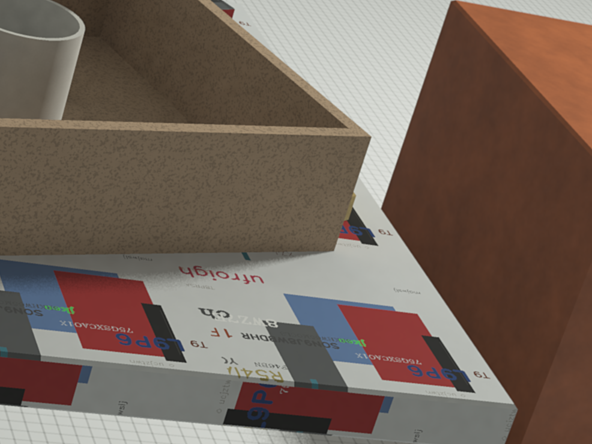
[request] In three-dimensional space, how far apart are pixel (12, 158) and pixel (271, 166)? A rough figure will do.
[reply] About 16 centimetres, straight-line.
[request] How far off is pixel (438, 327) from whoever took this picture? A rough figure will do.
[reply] 116 centimetres from the camera.
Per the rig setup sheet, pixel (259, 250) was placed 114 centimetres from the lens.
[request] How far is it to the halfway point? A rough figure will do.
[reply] That comes to 57 centimetres.
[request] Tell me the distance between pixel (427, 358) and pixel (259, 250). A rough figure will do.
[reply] I get 12 centimetres.
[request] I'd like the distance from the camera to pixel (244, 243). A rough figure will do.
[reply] The camera is 113 centimetres from pixel (244, 243).
